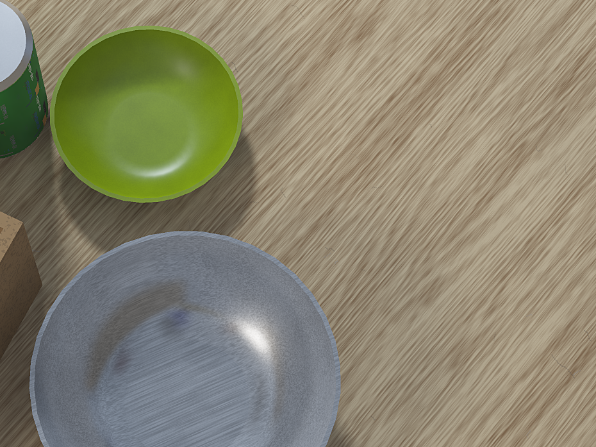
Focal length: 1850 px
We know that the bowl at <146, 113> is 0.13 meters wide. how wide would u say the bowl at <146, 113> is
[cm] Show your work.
Real size ≈ 13.0 cm, as given
There's nothing to calculate: the width is 13.0 cm.
